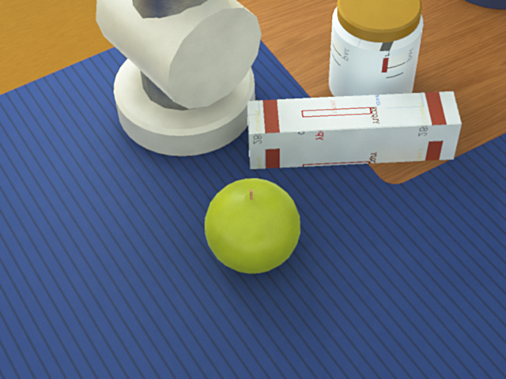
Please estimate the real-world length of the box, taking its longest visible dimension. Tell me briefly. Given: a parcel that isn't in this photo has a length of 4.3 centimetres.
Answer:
Roughly 18.2 centimetres.
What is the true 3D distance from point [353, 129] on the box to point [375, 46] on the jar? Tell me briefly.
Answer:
About 7.4 centimetres.
